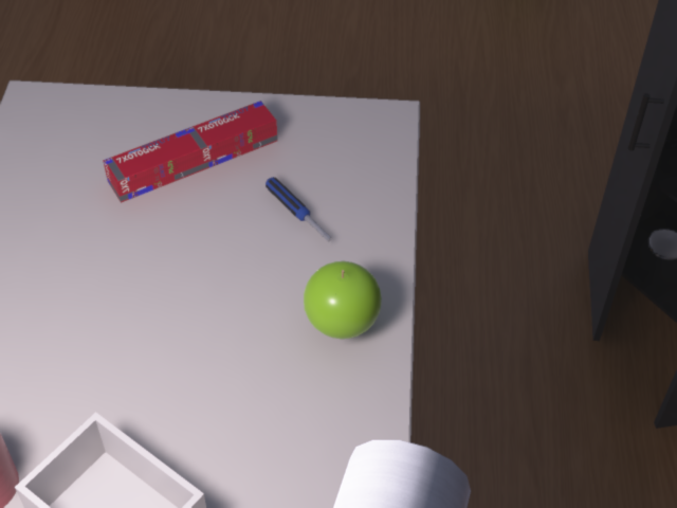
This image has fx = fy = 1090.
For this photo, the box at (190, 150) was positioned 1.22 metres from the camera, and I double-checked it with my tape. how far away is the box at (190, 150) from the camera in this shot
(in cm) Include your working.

Depth ≈ 122.0 cm, as given
So the depth is 122.0 cm.
